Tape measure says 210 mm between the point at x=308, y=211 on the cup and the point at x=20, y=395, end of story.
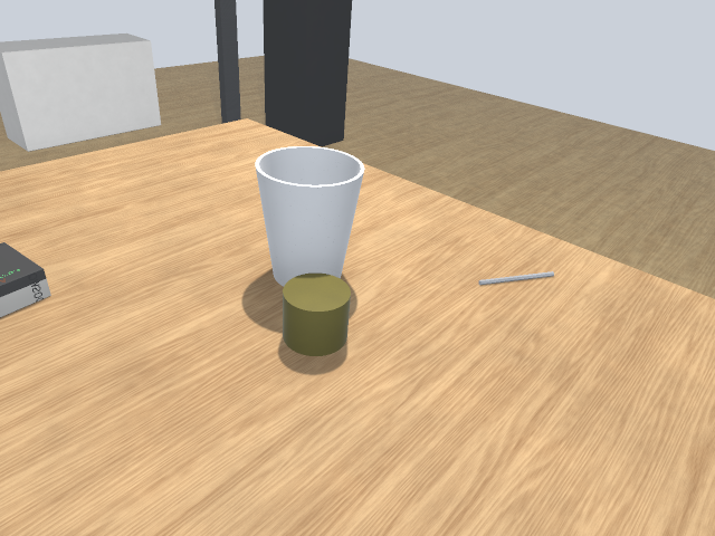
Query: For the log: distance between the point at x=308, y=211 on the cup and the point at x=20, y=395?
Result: Straight-line distance, the point at x=308, y=211 on the cup to the point at x=20, y=395: 210 mm.
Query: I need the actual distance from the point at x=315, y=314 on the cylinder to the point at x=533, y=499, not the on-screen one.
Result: Between the point at x=315, y=314 on the cylinder and the point at x=533, y=499, the distance is 163 mm.
